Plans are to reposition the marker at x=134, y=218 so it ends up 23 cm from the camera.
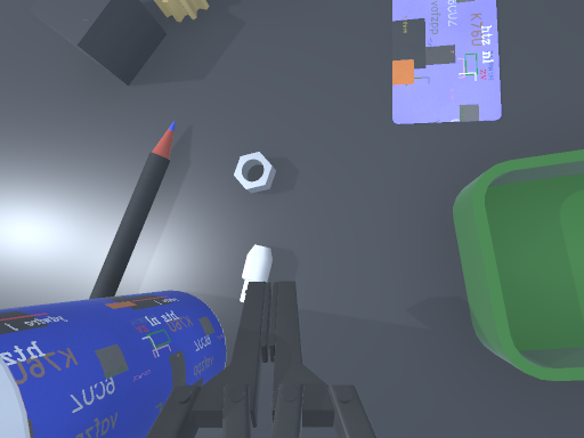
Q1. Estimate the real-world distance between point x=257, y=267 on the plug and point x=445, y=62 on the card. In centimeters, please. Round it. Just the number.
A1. 15

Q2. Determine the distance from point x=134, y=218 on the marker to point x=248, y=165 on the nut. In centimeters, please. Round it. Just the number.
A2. 7

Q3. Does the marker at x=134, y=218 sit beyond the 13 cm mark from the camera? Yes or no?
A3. Yes

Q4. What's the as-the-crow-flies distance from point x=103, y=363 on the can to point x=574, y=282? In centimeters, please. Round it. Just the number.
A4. 19

